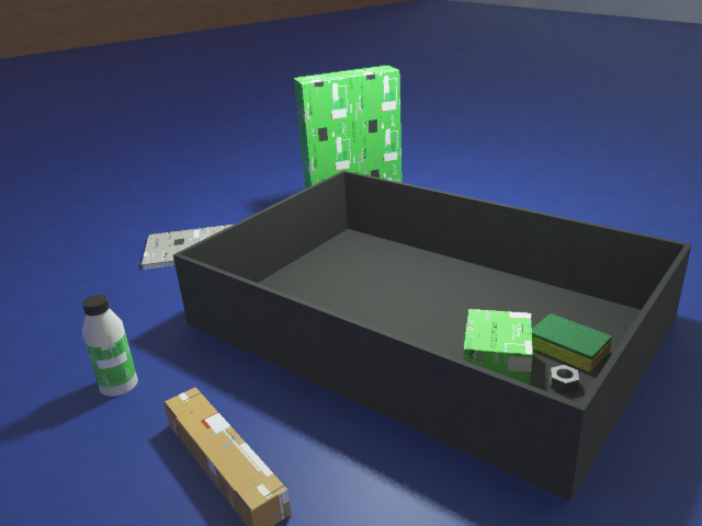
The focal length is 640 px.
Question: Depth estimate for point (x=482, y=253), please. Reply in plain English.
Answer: That's 107.7 cm.

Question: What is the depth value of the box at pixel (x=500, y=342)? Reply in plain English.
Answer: It's 79.1 cm away.

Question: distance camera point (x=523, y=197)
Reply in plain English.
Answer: Approximately 134.1 cm.

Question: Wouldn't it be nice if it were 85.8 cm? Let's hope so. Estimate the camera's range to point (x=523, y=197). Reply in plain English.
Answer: 134.1 cm, roughly.

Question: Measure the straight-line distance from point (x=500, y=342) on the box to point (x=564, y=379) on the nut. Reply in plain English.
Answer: Straight line: 9 cm.

